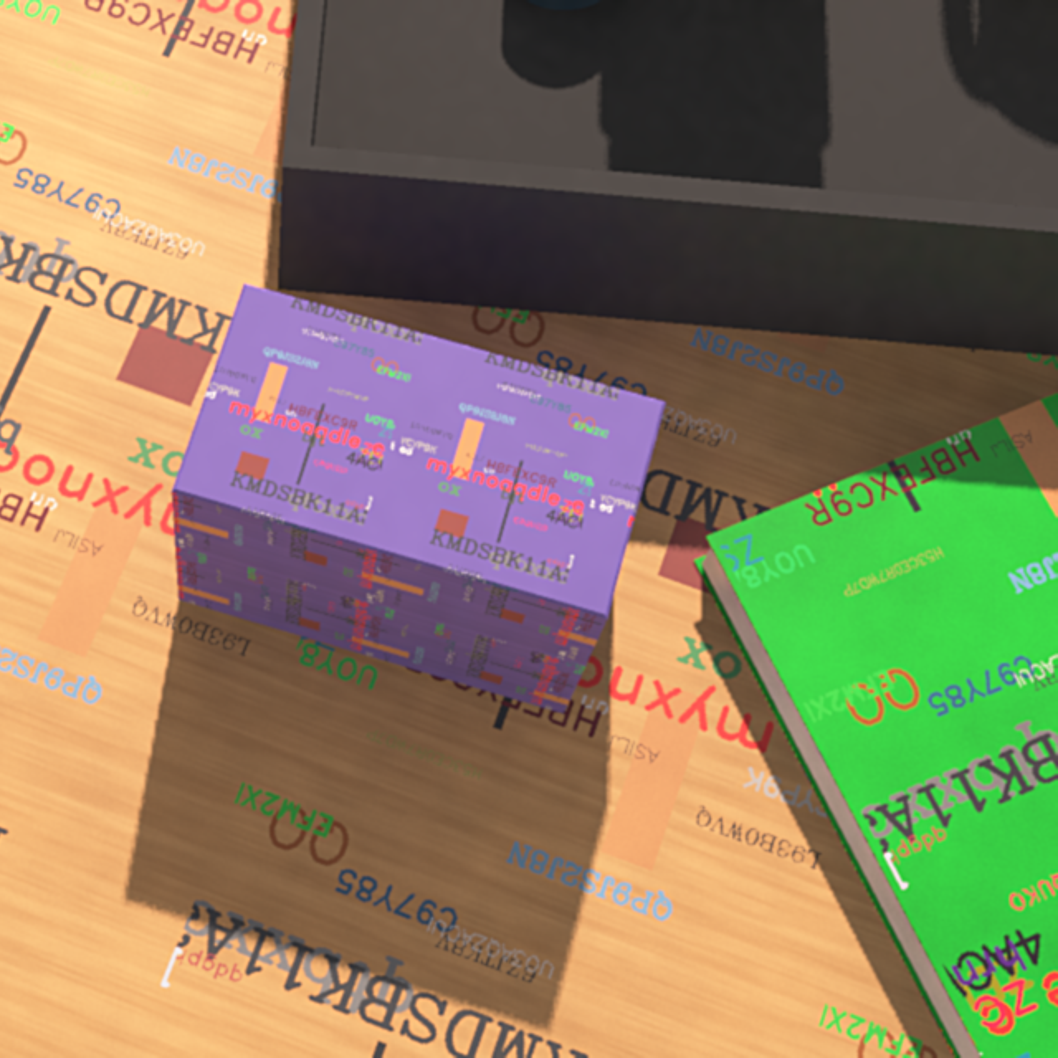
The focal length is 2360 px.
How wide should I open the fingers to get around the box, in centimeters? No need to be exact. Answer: 11 cm.
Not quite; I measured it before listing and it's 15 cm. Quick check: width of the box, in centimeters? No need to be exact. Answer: 15 cm.
